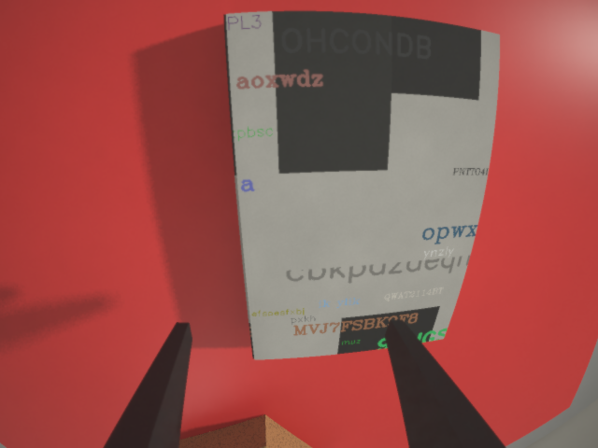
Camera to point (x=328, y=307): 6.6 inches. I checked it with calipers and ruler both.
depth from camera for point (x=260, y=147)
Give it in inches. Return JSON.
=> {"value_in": 5.1}
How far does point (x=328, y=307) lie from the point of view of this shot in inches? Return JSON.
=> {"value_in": 6.6}
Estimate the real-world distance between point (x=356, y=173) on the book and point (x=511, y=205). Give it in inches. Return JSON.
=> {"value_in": 4.6}
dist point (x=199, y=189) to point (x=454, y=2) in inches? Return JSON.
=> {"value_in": 6.2}
